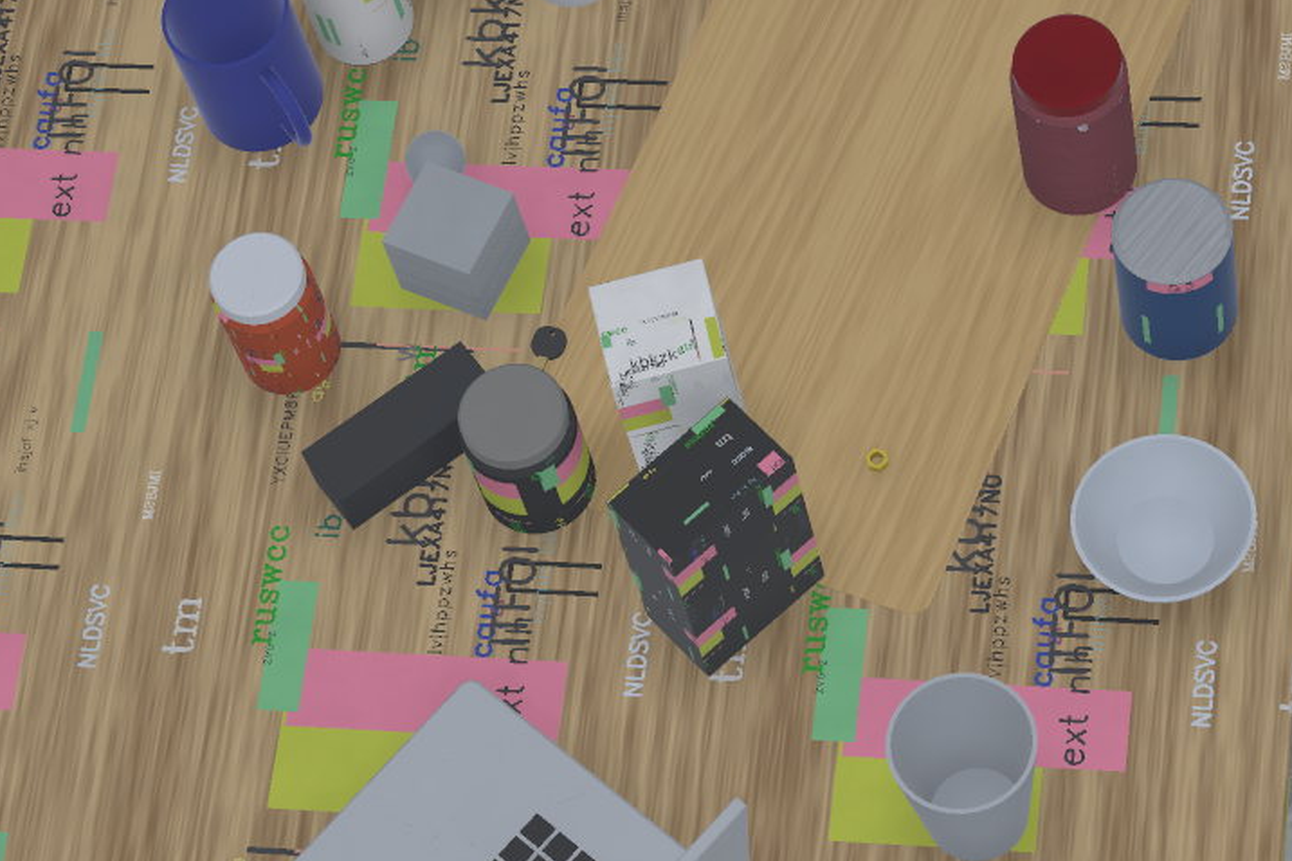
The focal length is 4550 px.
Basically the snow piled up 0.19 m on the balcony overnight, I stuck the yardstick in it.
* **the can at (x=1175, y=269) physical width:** 0.07 m
